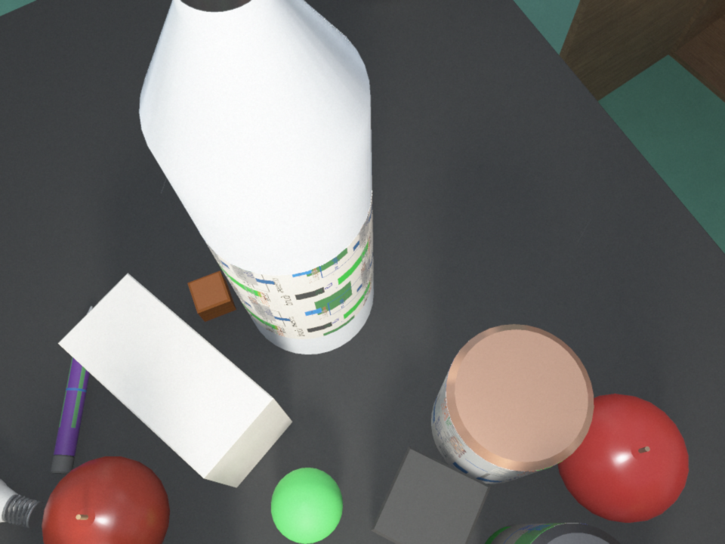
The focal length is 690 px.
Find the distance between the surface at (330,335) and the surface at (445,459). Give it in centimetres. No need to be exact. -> 11
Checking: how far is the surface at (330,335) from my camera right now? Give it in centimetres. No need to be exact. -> 43
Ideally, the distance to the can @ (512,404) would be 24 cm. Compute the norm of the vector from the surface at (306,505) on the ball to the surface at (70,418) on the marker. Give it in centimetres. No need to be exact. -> 17
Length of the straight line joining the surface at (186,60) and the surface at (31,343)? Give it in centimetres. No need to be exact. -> 33
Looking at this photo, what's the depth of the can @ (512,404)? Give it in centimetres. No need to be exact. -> 34
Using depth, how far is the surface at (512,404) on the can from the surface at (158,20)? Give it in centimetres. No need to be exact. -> 43
